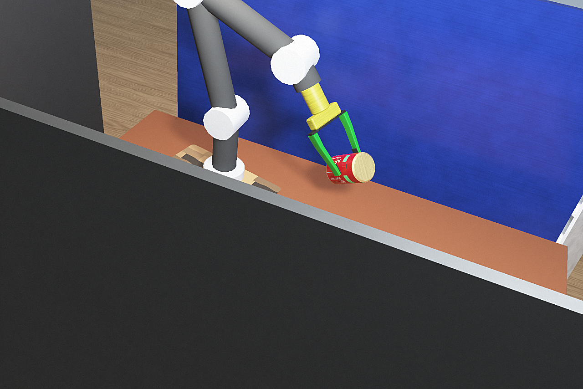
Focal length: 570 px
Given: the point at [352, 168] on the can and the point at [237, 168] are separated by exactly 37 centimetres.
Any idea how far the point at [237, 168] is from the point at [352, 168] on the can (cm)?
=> 37
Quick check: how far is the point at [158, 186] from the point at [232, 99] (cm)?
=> 77.7
